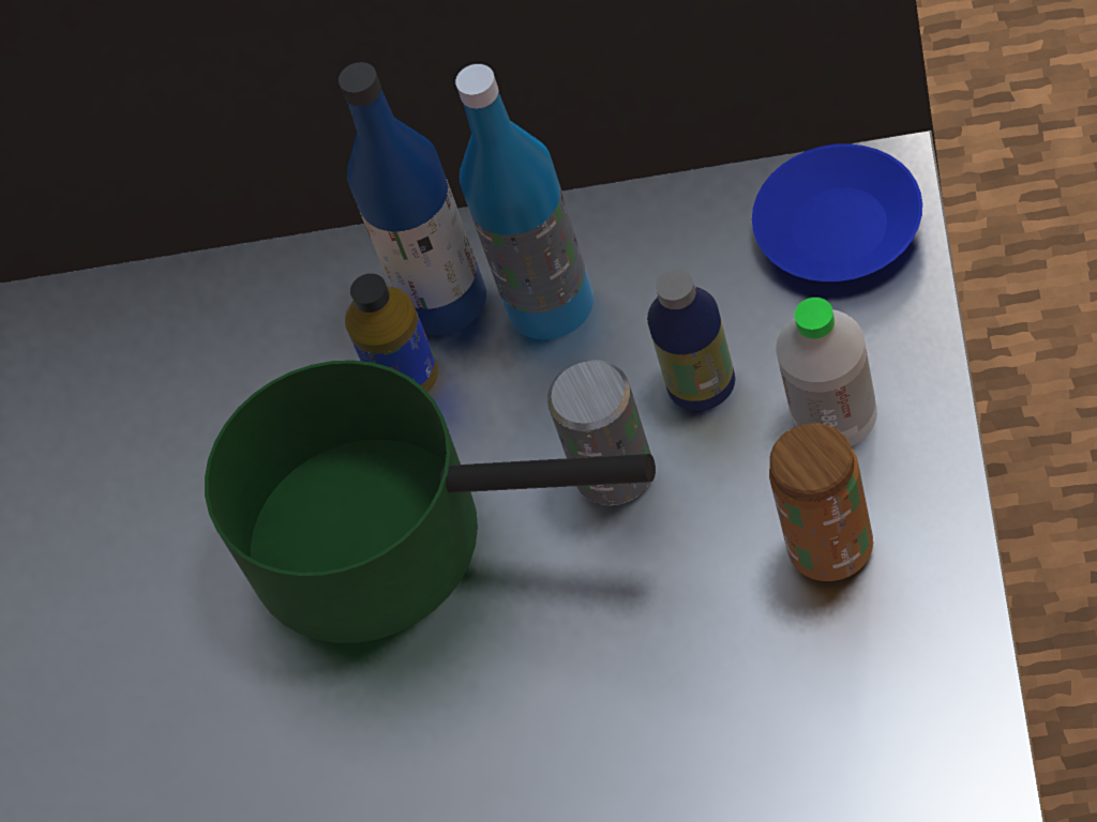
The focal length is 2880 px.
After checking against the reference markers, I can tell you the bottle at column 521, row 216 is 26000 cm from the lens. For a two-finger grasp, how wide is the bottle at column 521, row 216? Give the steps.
26000 cm can't be right, so I'll go by the picture.
Depth ≈ 231.2 cm
Edges: (471, 215), (559, 186)
Size in the image = √((559 - 471)² + (215 - 186)²) = 93 px
Actual size = depth · size in the image / focal length = 231.2 · 93 / 2880 = 7.5 cm
